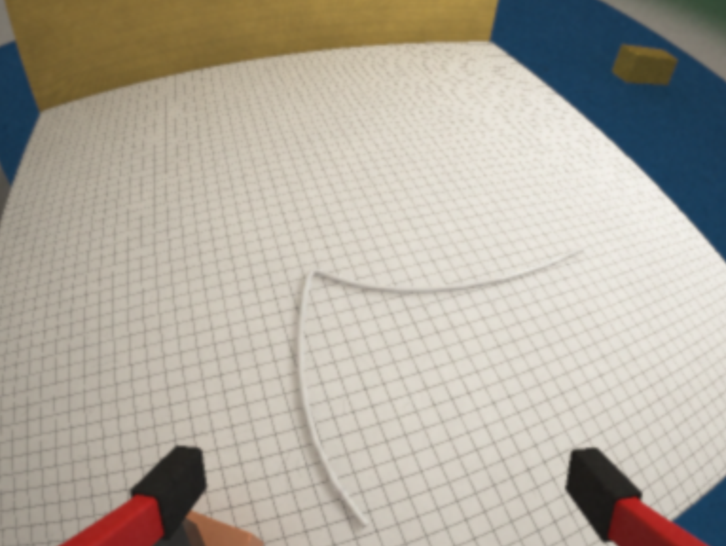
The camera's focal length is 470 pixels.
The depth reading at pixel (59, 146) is 48.2 cm.
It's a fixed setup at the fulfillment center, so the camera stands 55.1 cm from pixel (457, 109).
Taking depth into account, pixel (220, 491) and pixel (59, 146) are 47.2 cm apart.
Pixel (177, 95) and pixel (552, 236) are 49.1 cm apart.
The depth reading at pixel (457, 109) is 55.1 cm.
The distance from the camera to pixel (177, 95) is 55.5 cm.
